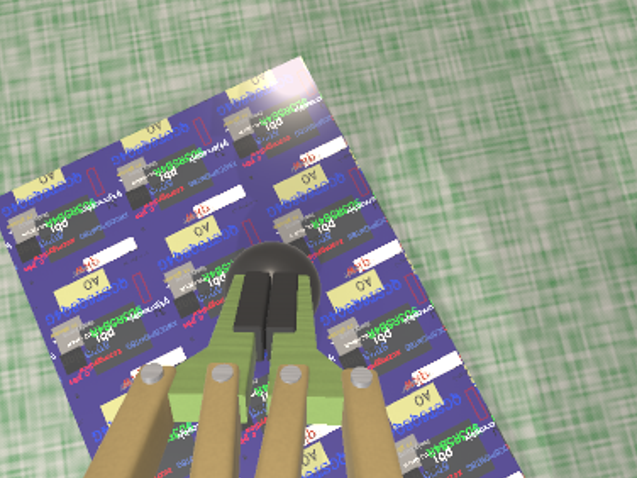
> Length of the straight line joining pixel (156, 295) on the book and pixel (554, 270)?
0.193 m
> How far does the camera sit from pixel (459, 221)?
0.223 m
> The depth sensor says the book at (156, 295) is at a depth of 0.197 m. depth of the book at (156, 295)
0.197 m
